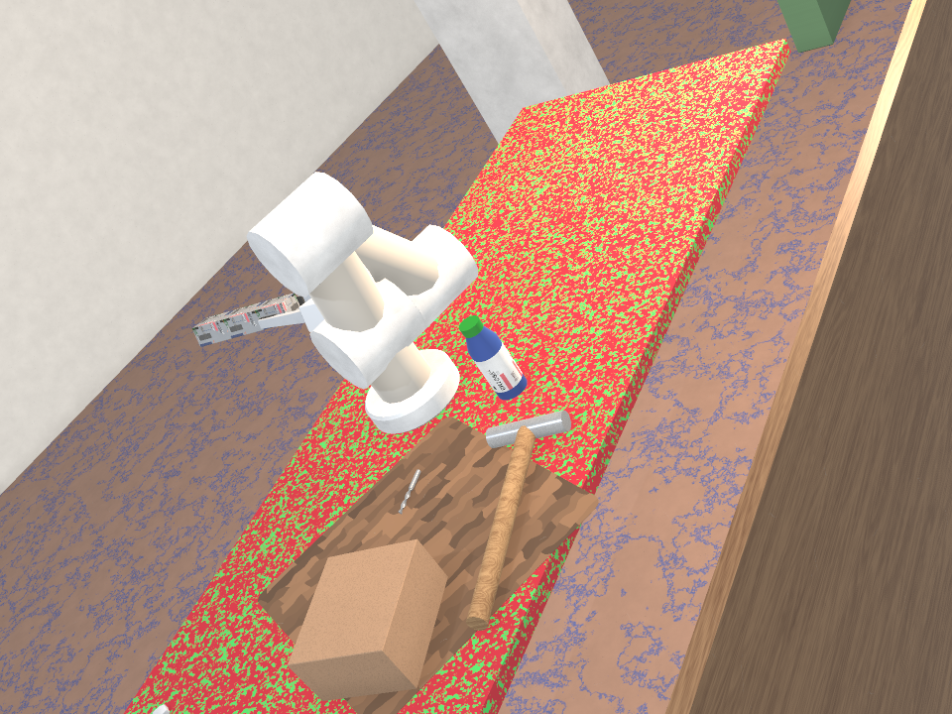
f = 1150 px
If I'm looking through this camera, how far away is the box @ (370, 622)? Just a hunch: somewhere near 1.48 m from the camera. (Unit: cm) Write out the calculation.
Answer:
Actual size ≈ 14.6 cm
Endpoints: (311, 603), (430, 637)
Apparent size = √((430 - 311)² + (637 - 603)²) = 124 px
Distance = focal length × actual size / apparent size = 1150 × 14.6 / 124 = 135.4 cm
